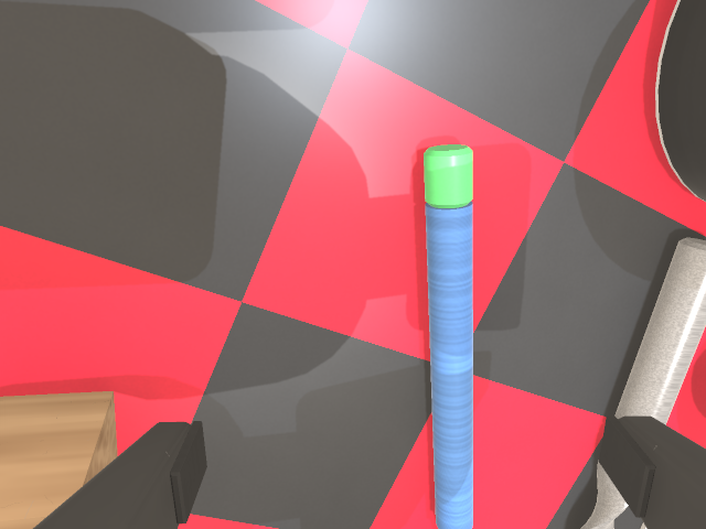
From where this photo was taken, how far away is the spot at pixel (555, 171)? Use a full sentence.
The scene depth at the spot at pixel (555, 171) is 0.127 m.

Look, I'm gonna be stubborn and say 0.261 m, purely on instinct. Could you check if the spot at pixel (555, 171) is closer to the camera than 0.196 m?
Yes.

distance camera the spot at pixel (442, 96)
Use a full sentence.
Along the camera's viewing axis, the spot at pixel (442, 96) is 0.115 m out.

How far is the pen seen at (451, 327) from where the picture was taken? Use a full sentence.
The z-distance from the camera to the pen seen at (451, 327) is 0.122 m.

